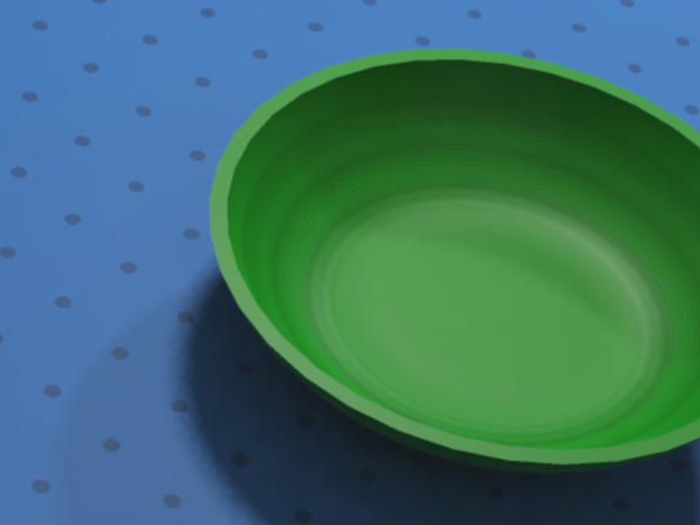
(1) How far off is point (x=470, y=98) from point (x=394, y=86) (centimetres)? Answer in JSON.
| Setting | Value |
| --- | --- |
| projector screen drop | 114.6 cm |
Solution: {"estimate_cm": 1.5}
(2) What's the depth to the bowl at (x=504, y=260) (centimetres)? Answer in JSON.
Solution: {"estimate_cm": 49}
